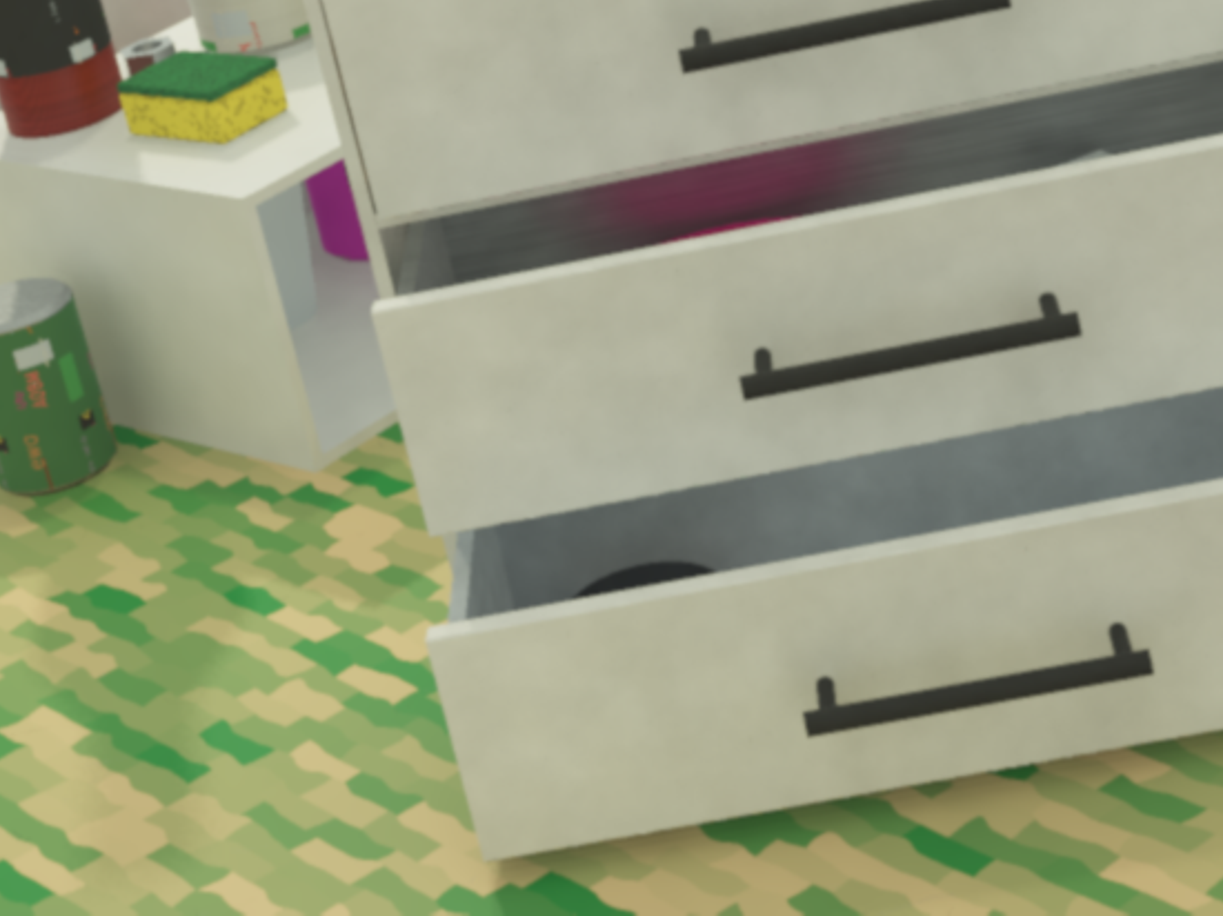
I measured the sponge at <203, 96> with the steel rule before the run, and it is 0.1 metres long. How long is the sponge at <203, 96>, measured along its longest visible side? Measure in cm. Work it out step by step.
Actual size ≈ 10.0 cm (as stated)
Answer: 10.0 cm
